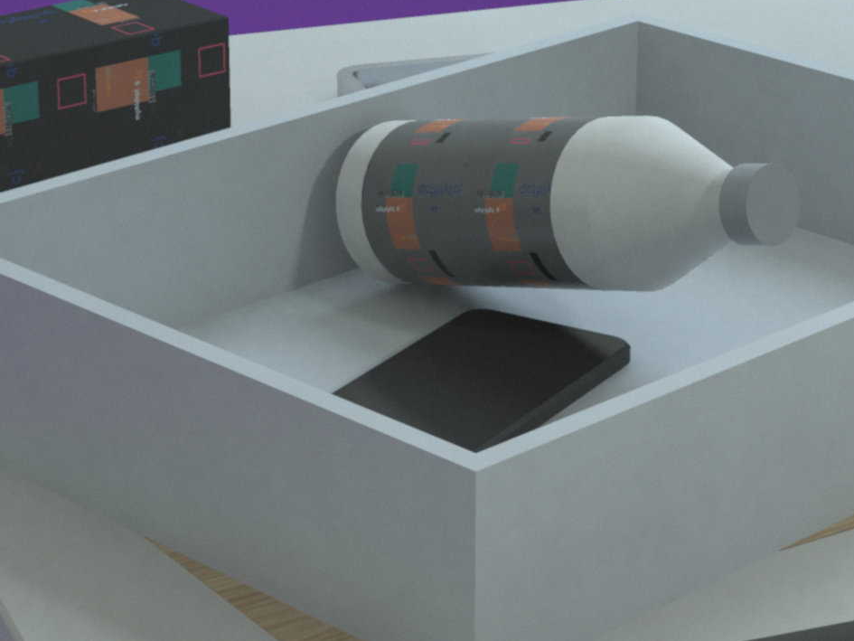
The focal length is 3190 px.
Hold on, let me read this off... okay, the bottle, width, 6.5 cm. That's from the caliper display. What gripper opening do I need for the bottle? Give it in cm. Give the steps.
Real span ≈ 6.5 cm, as given
Answer: 6.5 cm
